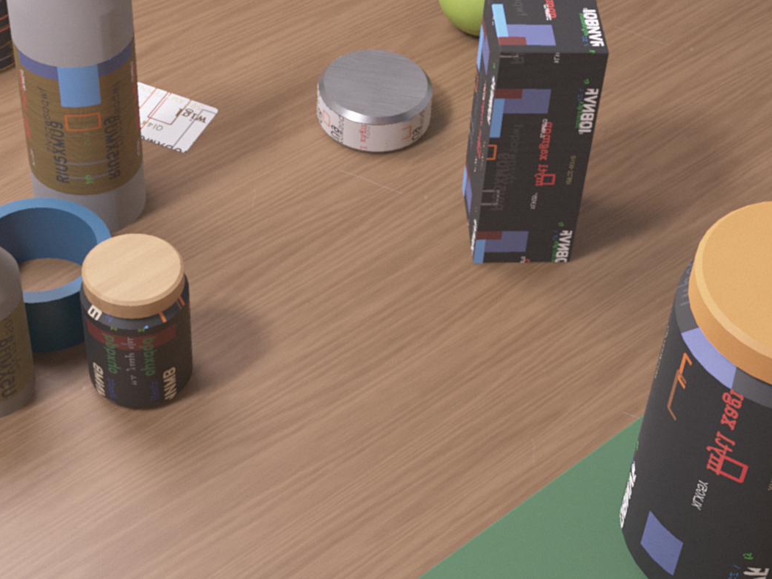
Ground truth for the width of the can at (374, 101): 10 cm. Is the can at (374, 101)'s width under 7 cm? no
